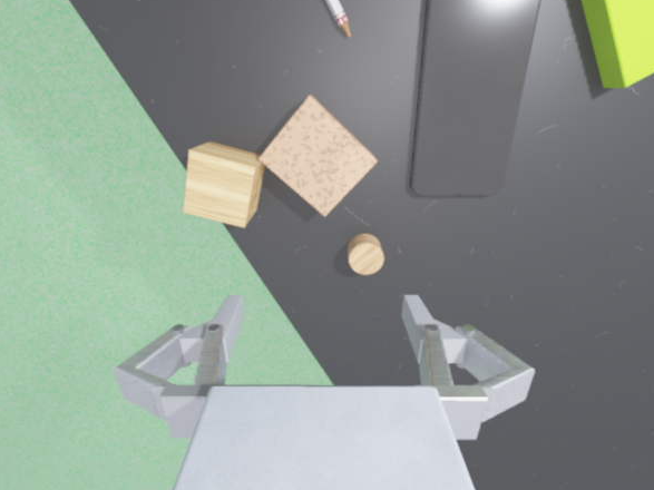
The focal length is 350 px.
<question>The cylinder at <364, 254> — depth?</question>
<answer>11.6 inches</answer>
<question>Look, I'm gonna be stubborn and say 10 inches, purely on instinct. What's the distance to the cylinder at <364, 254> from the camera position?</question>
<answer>11.6 inches</answer>
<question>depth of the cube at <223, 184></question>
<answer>9.8 inches</answer>
